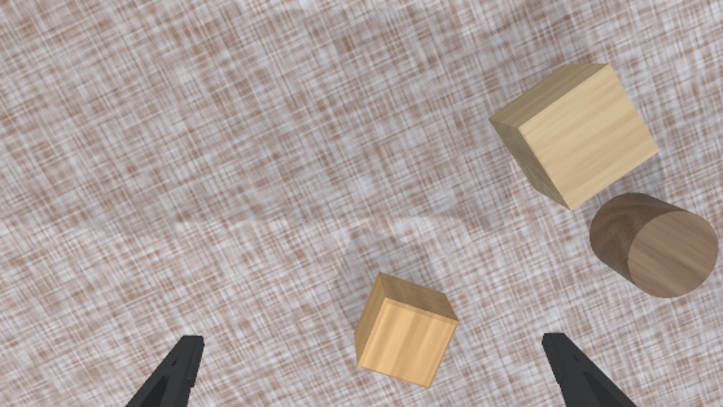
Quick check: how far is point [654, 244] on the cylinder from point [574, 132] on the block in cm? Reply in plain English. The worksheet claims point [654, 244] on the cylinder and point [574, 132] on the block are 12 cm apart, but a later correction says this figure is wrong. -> The distance is about 4.5 cm.
